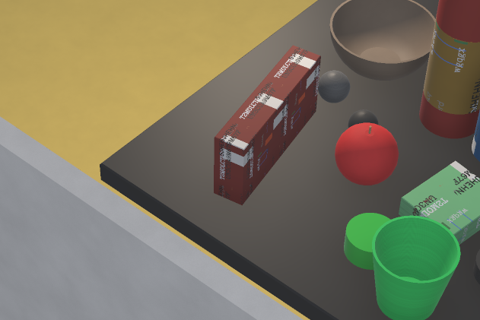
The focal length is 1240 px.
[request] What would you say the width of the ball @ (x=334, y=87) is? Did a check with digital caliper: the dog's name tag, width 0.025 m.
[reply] It measures about 0.04 m.
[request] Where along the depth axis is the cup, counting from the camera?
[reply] I'd estimate 1.32 m.
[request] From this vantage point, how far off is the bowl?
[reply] I'd say 1.6 m.
